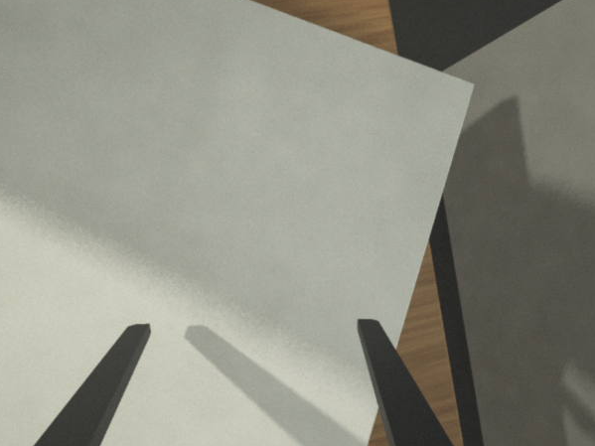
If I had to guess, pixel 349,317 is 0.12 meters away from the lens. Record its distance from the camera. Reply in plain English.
0.157 meters from the camera.

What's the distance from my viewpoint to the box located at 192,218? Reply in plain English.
About 0.145 meters from the camera.

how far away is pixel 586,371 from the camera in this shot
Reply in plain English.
The camera is 0.633 meters from pixel 586,371.

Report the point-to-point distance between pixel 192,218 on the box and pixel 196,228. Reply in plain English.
Close to 0.004 meters.

